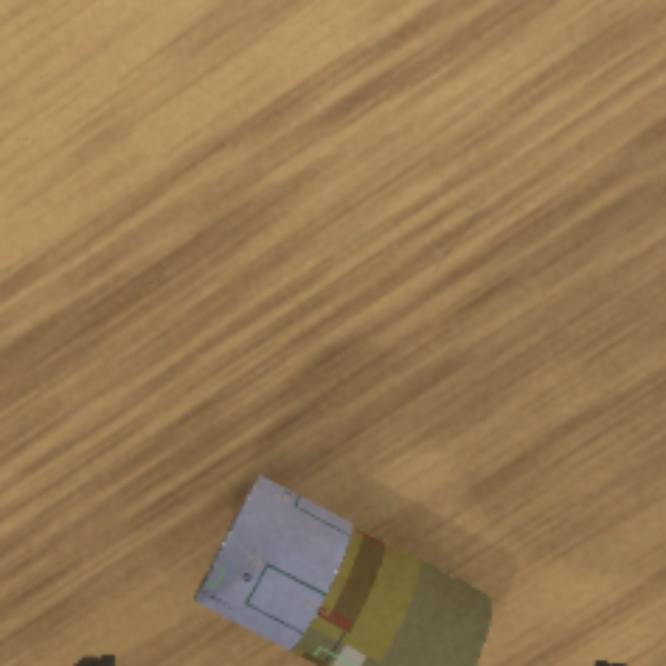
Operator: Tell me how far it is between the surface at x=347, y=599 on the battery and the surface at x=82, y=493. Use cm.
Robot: approximately 6 cm
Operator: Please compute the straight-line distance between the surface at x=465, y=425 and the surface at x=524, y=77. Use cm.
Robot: approximately 7 cm
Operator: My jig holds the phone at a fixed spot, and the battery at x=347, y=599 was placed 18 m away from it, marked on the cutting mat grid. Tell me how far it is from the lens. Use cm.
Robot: I think there's been a mix-up: it looks like 18 cm, not 18 m.
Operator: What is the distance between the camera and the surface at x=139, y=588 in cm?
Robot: approximately 21 cm
